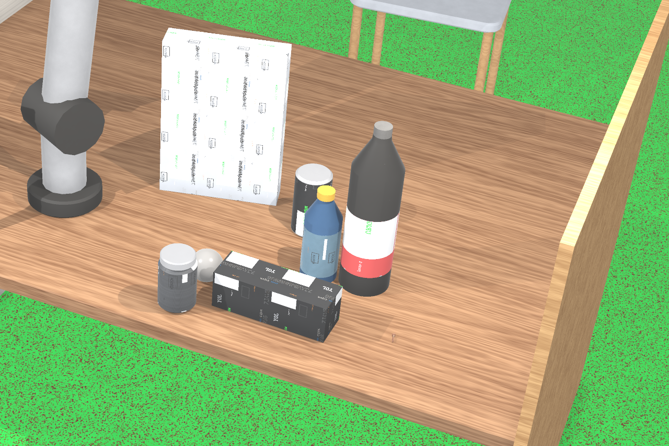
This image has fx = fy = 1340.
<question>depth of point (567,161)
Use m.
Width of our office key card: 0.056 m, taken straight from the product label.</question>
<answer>Around 2.69 m</answer>
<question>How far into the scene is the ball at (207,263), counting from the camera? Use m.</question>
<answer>Around 2.23 m</answer>
